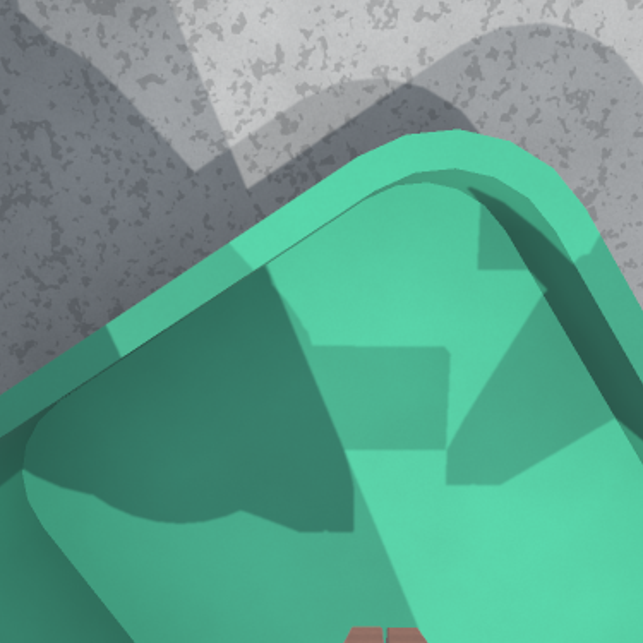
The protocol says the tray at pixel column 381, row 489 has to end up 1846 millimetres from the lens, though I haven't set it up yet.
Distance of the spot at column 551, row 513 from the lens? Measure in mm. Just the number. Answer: 184
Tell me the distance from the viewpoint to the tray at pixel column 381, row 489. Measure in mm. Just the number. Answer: 184
